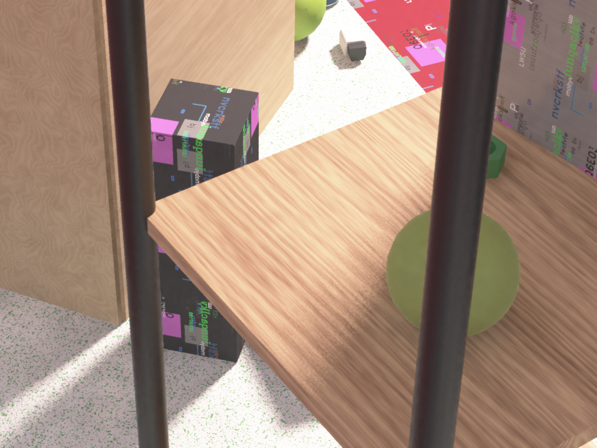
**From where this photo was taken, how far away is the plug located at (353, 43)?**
152.2 cm.

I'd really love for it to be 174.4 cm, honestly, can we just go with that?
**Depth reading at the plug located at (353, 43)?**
152.2 cm.

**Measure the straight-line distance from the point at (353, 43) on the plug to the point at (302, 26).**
5.2 cm.

